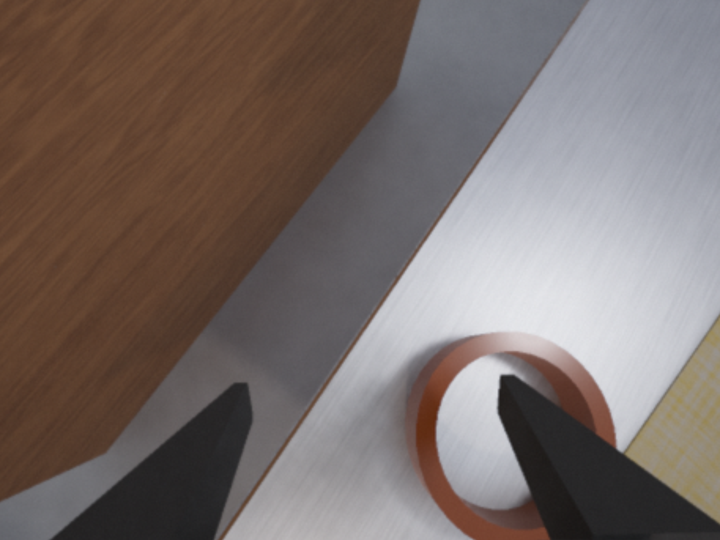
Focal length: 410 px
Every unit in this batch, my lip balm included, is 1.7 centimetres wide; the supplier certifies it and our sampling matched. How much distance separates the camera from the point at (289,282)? 93 centimetres
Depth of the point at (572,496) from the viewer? 10.2 centimetres
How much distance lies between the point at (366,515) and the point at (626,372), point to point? 15.7 centimetres
